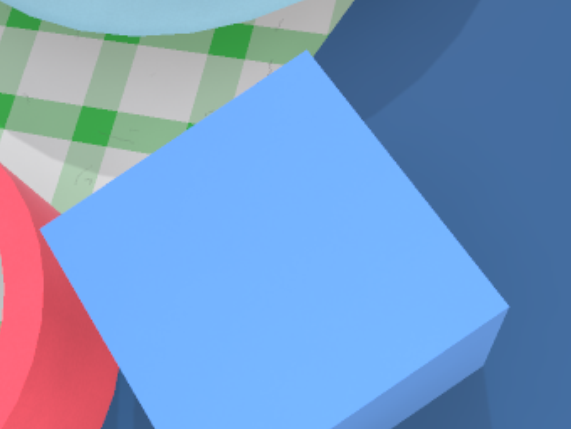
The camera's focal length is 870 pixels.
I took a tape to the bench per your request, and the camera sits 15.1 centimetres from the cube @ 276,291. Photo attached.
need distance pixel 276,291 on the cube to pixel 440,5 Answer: I get 11.5 centimetres.
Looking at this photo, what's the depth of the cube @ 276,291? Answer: Depth: 15.1 centimetres.
